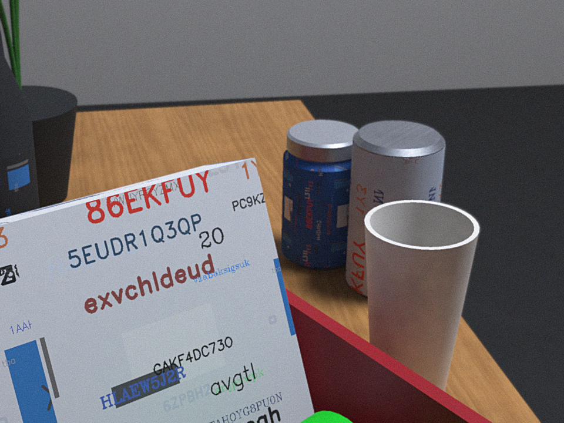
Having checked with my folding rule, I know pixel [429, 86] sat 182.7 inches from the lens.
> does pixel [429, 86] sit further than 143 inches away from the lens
yes
